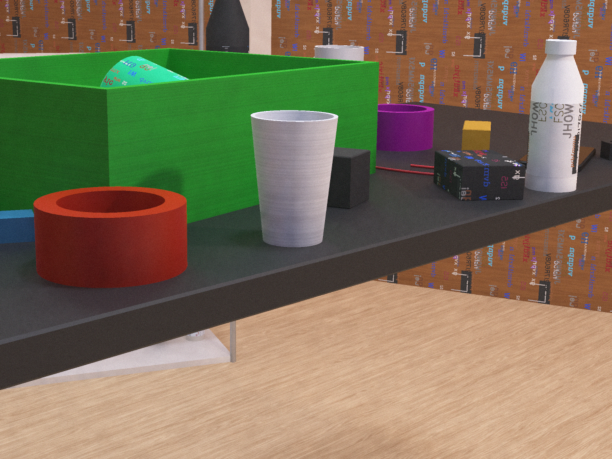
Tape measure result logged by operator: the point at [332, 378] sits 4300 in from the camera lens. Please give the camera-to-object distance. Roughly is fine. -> I think there's been a mix-up: it looks like 105 in, not 4300 in.
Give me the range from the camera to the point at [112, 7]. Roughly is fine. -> 148 in
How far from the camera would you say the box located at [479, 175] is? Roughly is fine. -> 38 in
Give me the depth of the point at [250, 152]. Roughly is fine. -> 36 in
